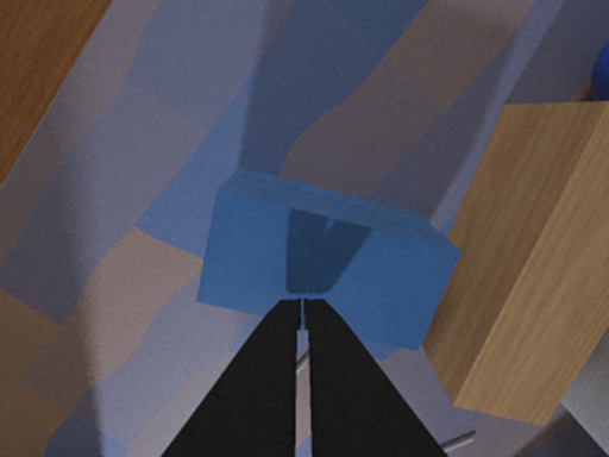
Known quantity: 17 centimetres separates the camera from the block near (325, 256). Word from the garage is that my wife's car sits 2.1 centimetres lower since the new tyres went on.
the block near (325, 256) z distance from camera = 17 centimetres
